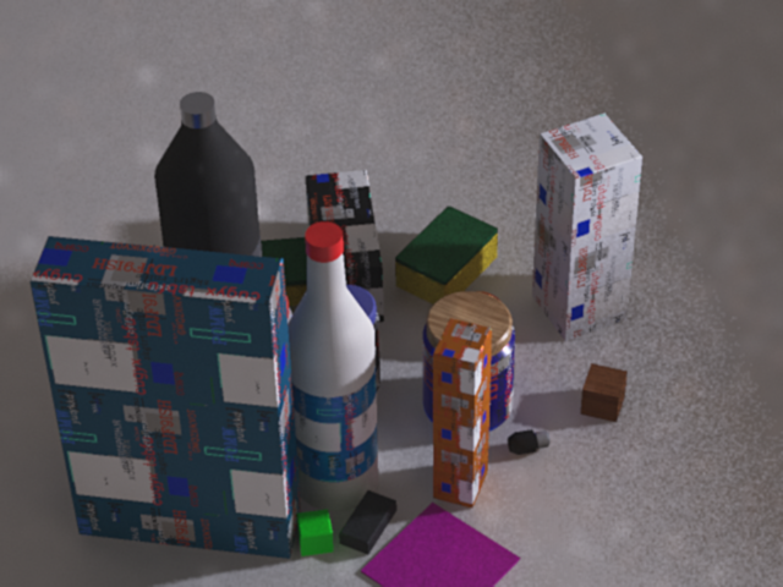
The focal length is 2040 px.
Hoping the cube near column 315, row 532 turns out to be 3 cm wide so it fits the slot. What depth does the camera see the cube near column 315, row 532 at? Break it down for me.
Actual size ~ 2.7 cm
Endpoints: (299, 534), (330, 530)
Size in the image = sqrt((330 - 299)**2 + (534 - 530)**2) = 31 px
Distance from the camera = focal length * actual size / size in the image = 2040 * 2.7 / 31 = 177.7 cm
